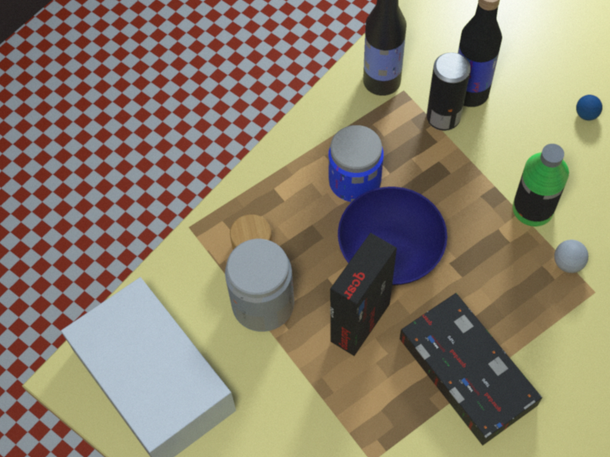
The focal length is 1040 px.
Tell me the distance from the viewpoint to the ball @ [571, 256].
approx. 1.43 meters
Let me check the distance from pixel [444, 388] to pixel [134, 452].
approx. 0.41 meters
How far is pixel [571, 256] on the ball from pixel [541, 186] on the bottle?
approx. 0.11 meters
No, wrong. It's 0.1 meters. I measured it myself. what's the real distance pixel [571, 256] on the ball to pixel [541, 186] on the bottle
0.1 meters
